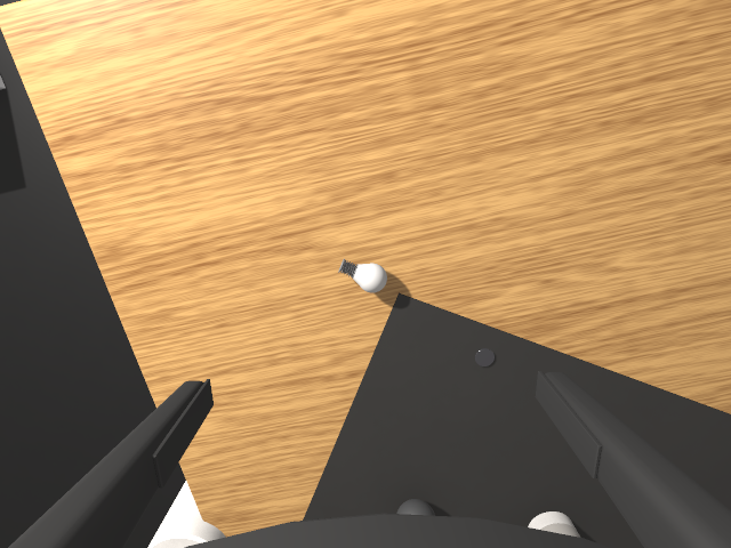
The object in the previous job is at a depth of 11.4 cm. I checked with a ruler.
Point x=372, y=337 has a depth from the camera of 39.1 cm.
